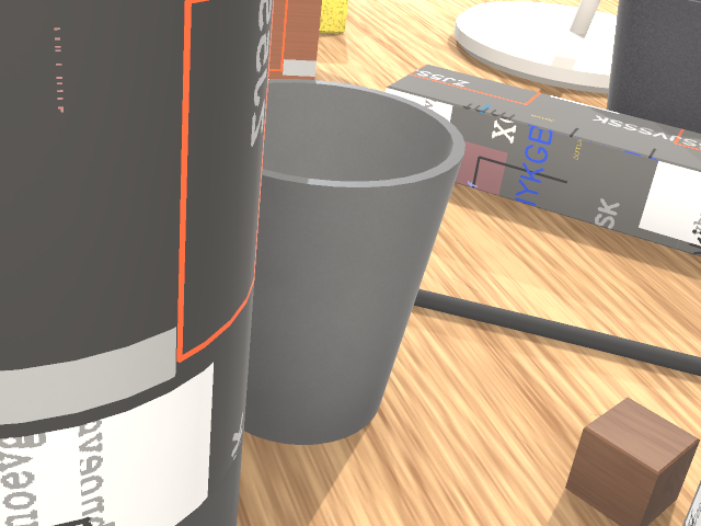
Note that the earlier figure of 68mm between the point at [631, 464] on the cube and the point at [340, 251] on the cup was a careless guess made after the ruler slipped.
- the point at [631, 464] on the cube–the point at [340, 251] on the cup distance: 89mm
